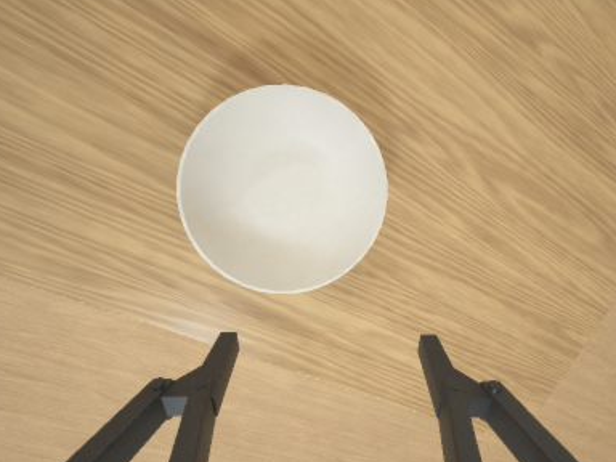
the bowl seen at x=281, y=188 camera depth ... 34.2 cm.
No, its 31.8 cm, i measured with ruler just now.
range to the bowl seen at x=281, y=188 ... 31.8 cm.
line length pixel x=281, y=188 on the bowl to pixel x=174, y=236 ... 10.7 cm.
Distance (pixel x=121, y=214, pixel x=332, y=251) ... 18.9 cm.
